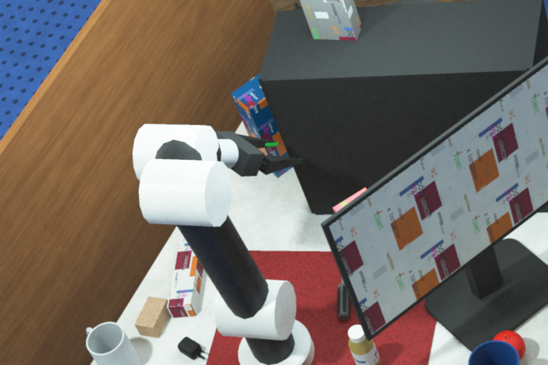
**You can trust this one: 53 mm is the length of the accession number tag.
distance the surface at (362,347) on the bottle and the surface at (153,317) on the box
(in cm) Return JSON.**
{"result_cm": 45}

